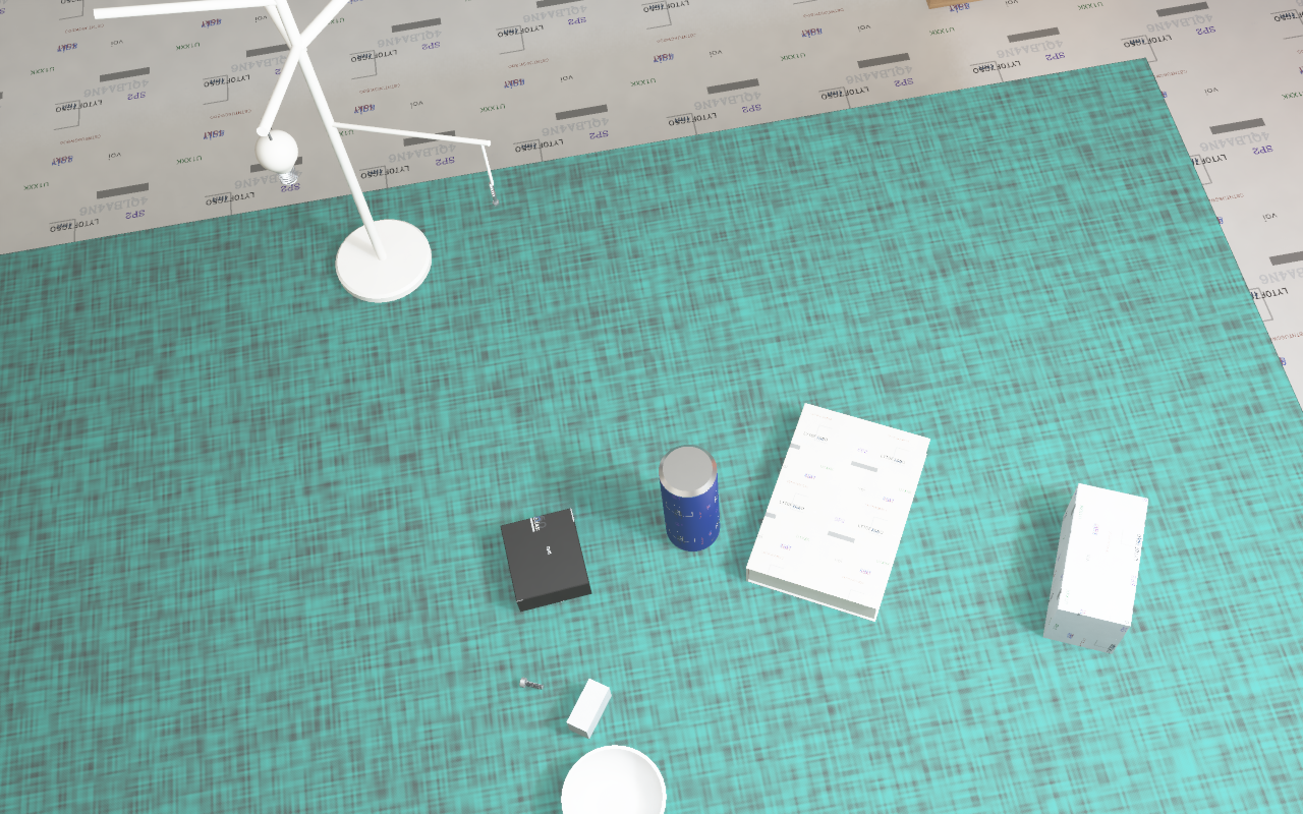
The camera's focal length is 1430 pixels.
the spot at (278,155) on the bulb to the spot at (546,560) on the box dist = 0.45m.
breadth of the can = 0.05m.
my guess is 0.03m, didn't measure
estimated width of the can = 0.05m.
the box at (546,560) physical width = 0.07m.
